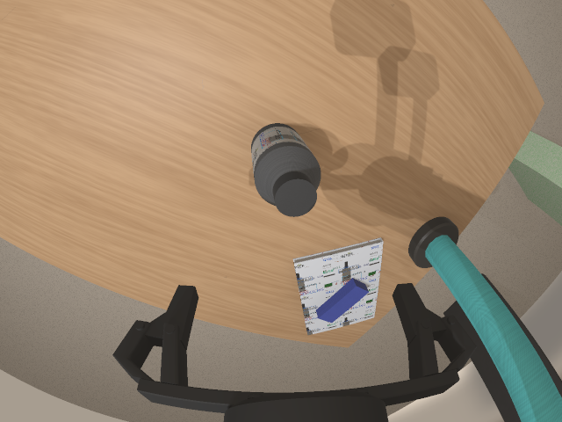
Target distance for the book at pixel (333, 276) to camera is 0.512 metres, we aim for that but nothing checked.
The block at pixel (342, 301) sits 0.391 metres from the camera.
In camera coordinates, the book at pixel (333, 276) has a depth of 0.383 metres.
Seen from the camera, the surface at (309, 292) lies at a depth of 0.394 metres.
